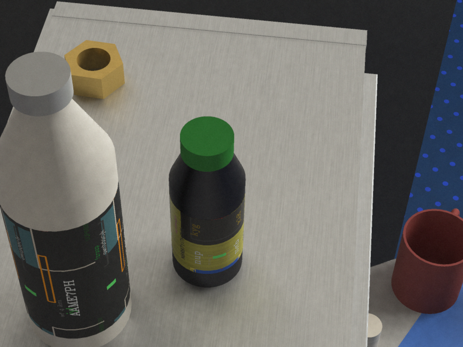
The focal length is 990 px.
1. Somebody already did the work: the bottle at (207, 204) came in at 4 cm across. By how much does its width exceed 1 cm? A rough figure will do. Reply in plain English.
Going by the figure you gave, it's 3 cm.
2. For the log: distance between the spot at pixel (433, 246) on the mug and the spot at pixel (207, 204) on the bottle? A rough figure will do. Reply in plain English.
It comes to 77 cm.
